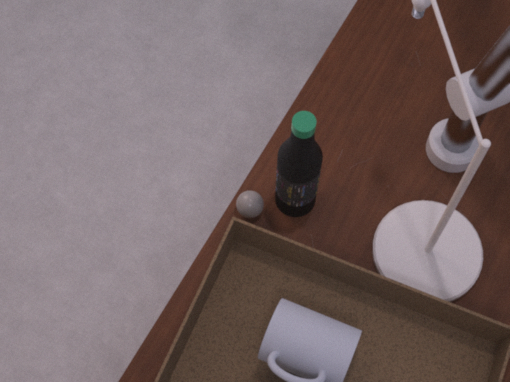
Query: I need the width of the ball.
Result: 1.5 inches
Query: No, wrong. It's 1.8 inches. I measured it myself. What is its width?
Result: 1.8 inches
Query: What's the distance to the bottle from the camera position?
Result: 51.2 inches
